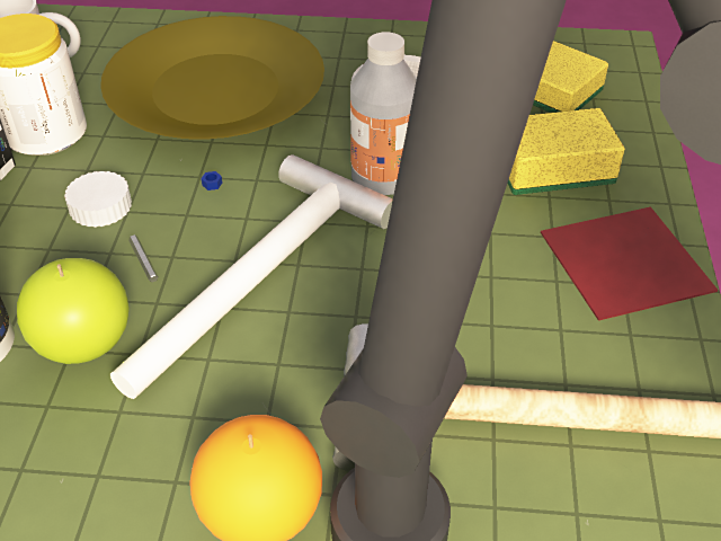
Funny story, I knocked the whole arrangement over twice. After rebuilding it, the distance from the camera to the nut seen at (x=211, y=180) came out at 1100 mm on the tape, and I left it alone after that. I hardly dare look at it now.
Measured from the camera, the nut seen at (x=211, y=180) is 1100 mm away.
